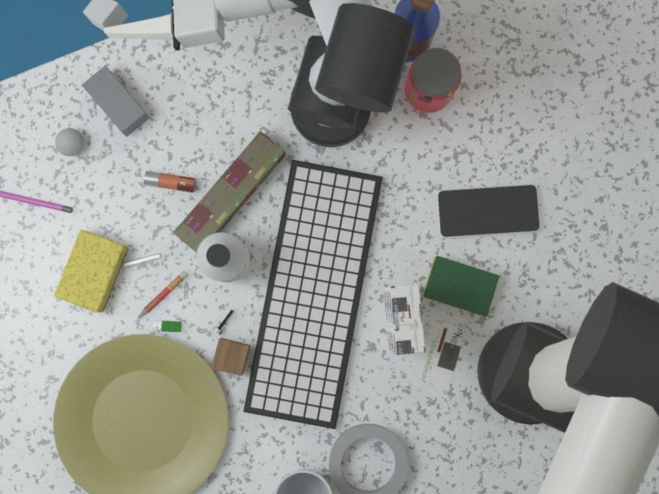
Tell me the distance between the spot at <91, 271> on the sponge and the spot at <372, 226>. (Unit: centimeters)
Around 39.1 cm.
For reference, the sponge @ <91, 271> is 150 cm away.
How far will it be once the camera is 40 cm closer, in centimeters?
110 cm.
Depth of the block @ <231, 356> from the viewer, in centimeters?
Around 149.2 cm.
